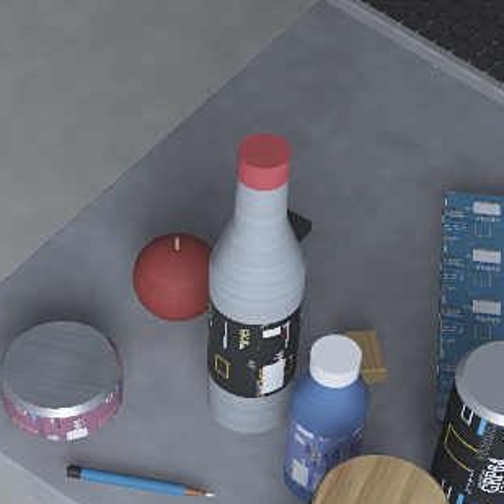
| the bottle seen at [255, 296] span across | 6 cm. |
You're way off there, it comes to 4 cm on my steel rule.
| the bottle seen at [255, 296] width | 4 cm. |
